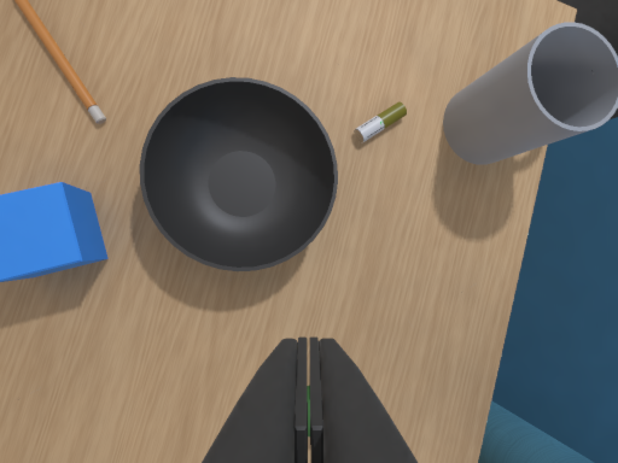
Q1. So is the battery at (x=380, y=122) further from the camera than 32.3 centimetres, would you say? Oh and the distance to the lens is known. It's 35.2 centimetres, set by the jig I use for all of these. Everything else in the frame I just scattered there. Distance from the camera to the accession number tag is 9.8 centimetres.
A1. yes

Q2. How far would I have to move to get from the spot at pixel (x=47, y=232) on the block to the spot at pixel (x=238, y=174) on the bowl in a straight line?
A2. Straight line: 14.5 centimetres.

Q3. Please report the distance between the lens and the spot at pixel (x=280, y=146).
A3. 34 centimetres from the camera.

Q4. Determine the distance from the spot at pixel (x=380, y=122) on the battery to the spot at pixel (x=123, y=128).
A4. Straight line: 22 centimetres.

